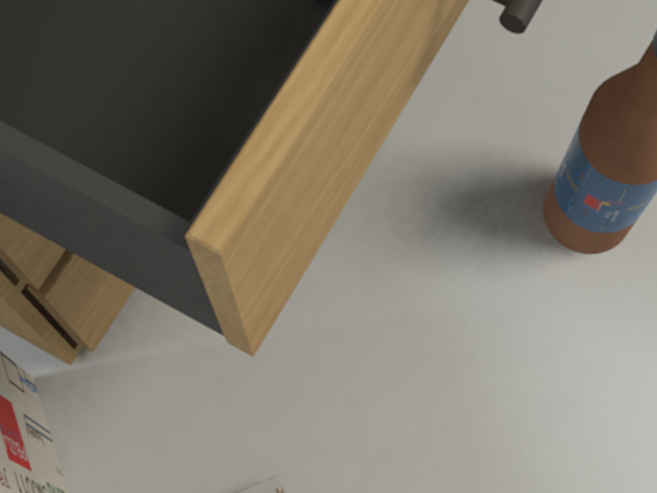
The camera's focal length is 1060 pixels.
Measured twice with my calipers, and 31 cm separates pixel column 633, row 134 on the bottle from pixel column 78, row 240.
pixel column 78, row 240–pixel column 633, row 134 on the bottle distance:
31 cm
